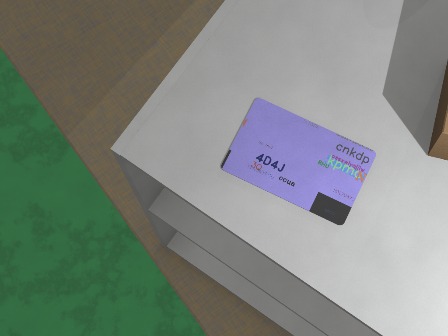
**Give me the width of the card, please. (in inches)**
2.1 inches

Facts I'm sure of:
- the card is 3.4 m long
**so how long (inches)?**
About 3.4 inches, going by the photo. Is 3.4 m a typo?

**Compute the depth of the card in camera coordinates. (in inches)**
23.8 inches

